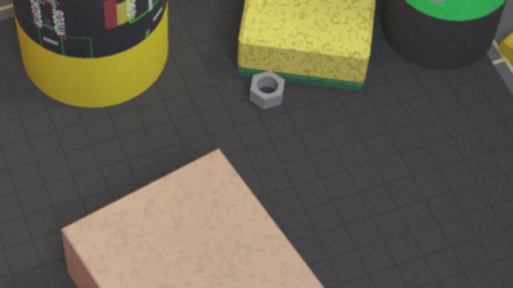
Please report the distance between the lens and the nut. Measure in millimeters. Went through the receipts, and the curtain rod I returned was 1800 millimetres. 643 millimetres
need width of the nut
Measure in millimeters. 16 millimetres
